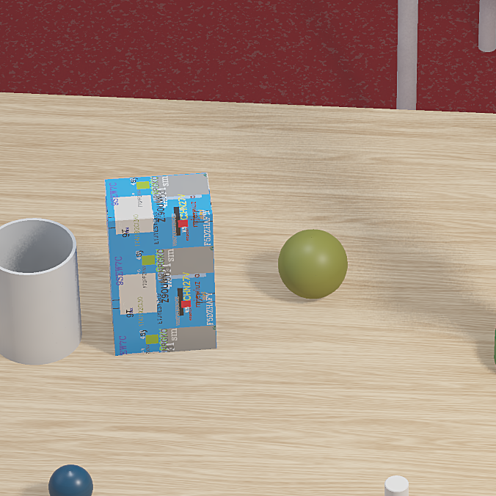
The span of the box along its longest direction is 0.17 m.
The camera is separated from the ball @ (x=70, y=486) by 2.89 m.
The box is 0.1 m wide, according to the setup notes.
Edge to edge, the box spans 0.1 m.
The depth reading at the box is 3.15 m.
